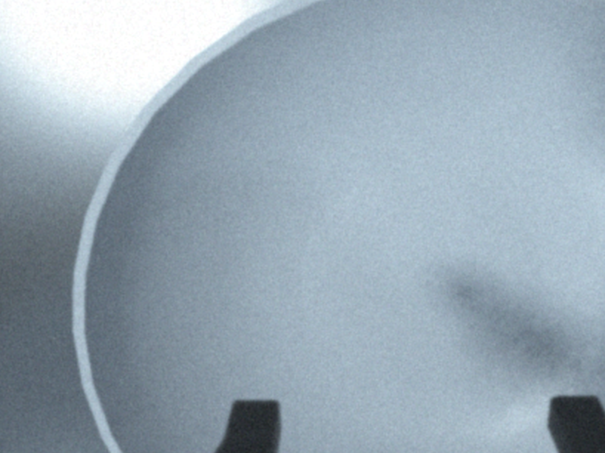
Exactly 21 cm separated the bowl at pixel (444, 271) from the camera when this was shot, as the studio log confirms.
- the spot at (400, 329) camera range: 21.8 cm
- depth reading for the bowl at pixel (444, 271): 21 cm
